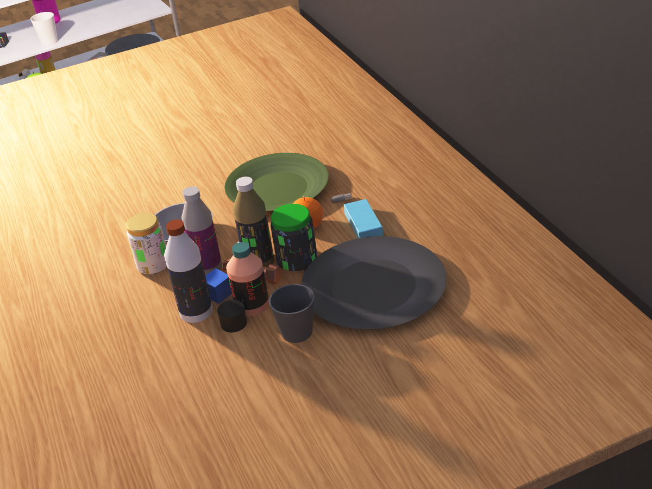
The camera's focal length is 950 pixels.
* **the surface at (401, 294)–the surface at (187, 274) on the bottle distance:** 0.4 meters
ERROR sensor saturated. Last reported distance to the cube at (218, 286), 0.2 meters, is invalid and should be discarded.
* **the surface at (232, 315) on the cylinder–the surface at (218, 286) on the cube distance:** 0.1 meters
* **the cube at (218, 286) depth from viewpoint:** 1.7 meters
